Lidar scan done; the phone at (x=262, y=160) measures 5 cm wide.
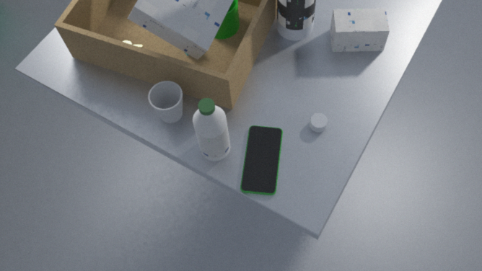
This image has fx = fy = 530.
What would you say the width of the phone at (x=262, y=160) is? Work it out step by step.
Actual size = 5.0 cm (given)
There's nothing to calculate: the width is 5.0 cm.
